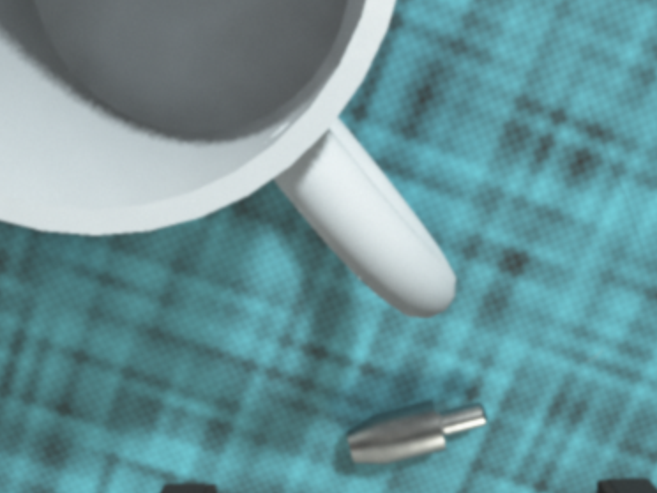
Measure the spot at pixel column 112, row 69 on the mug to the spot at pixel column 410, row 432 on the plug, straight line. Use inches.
4 inches

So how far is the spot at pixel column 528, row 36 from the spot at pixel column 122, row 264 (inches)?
4 inches

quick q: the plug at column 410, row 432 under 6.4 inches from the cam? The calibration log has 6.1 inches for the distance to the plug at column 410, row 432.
yes

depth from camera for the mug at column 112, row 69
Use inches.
5.5 inches

